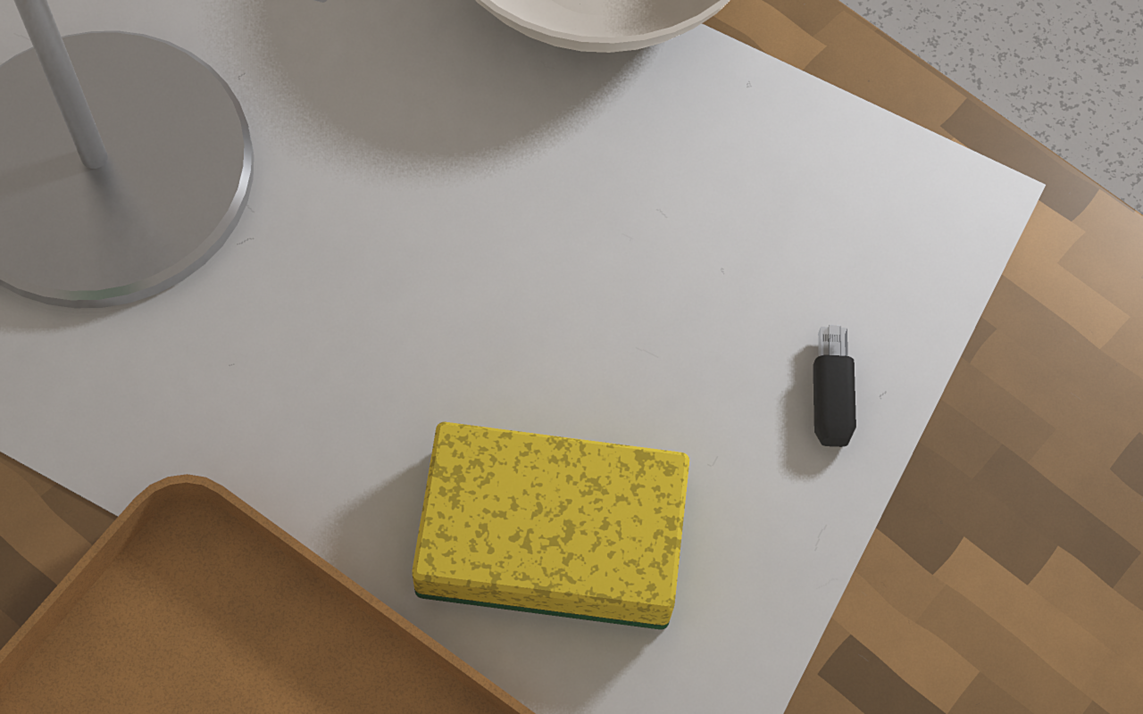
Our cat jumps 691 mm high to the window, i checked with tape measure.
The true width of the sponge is 71 mm.
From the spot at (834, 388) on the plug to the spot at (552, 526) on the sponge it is 138 mm.
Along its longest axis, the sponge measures 104 mm.
